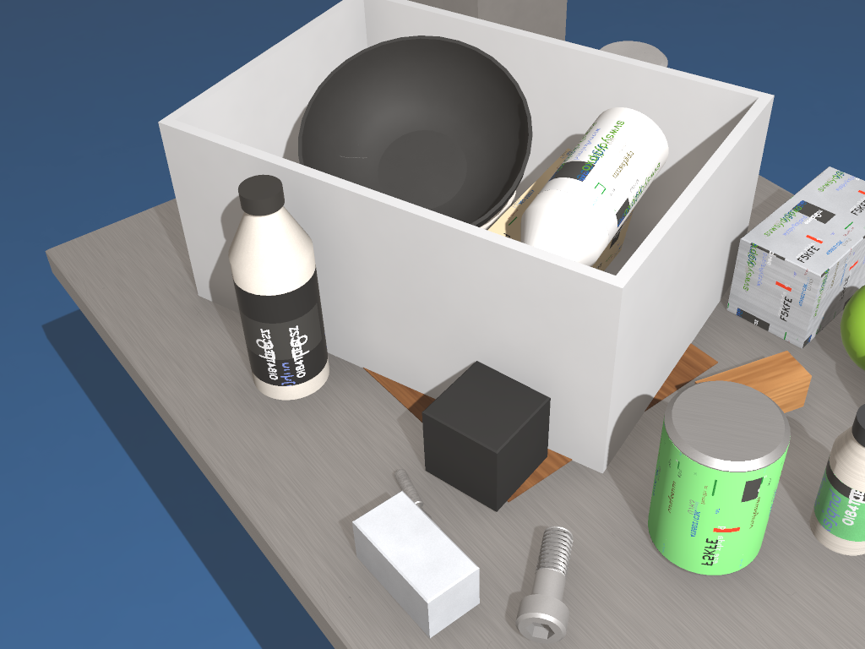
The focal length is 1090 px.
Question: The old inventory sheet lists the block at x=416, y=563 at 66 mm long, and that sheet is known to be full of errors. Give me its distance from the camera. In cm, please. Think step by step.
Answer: True size: about 8.7 cm
Edge pixels: (371, 510), (464, 614)
Size in the image = sqrt((464 - 371)^2 + (614 - 510)^2) = 140 px
Depth = focal length * true size / size in the image = 1090 * 8.7 / 140 = 67.7 cm
